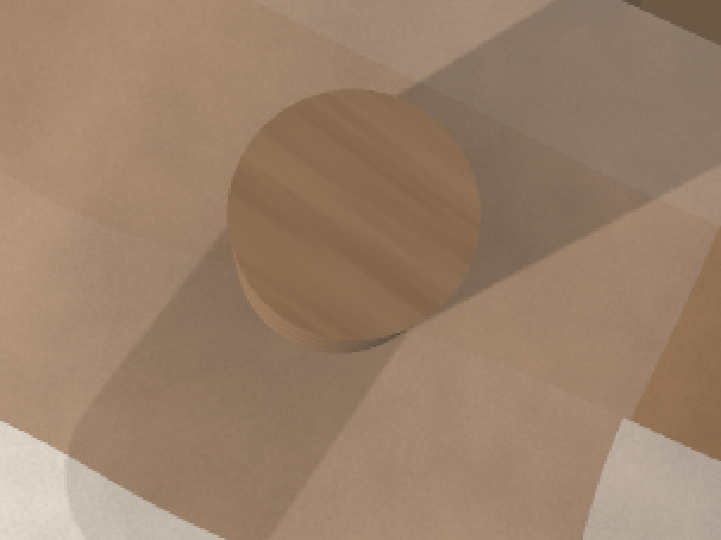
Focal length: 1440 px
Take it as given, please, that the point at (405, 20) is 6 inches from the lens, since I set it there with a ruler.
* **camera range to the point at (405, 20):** 6 inches.
